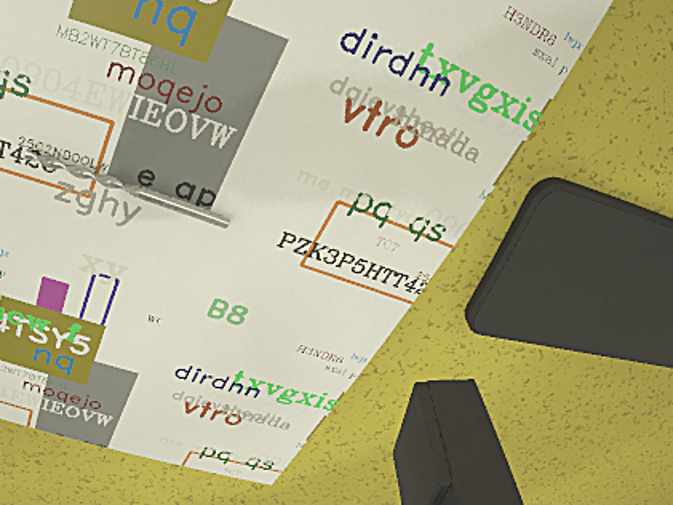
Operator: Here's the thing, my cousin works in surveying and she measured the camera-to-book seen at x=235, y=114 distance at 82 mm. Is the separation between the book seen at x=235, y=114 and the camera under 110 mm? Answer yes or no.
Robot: yes
